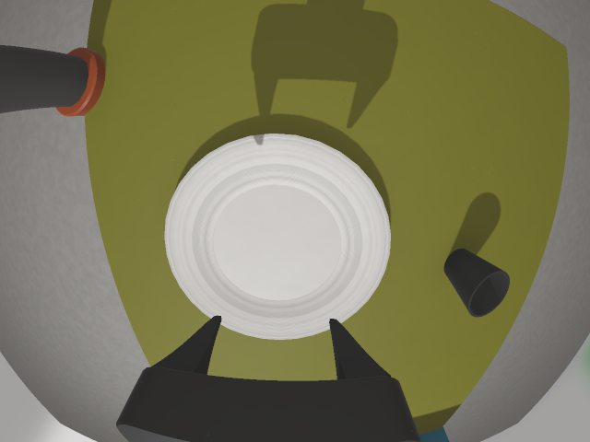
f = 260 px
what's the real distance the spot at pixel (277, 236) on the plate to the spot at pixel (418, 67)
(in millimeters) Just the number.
252

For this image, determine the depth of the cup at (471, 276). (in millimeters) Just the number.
255

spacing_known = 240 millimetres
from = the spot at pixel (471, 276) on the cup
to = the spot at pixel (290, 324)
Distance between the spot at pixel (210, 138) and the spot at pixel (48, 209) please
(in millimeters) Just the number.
1610

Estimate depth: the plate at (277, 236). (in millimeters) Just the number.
301

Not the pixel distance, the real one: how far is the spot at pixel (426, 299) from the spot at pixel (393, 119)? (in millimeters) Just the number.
261

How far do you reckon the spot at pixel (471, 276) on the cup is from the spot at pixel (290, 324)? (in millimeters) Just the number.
240

